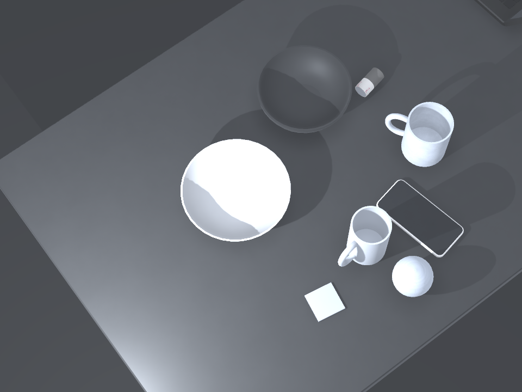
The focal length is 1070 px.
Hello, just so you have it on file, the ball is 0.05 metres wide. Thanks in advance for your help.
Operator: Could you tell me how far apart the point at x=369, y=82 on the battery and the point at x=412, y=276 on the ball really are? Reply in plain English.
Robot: 0.29 metres
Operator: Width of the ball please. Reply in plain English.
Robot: 0.05 metres wide.
